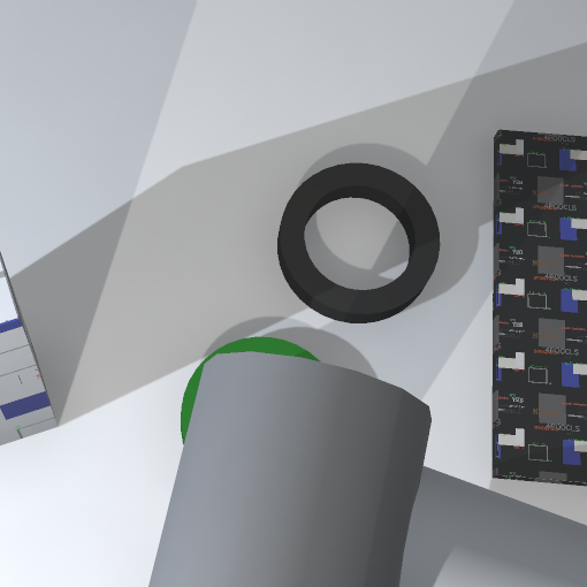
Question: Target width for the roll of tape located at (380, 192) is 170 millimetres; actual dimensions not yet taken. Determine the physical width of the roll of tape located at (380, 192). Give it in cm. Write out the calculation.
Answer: Distance ≈ 94.6 cm
Edges: (288, 201), (425, 283)
Size in pixels = √((425 - 288)² + (283 - 201)²) = 160 px
Focal length ≈ 1380 px
Actual size = distance · size in pixels / focal length = 94.6 · 160 / 1380 = 11.0 cm
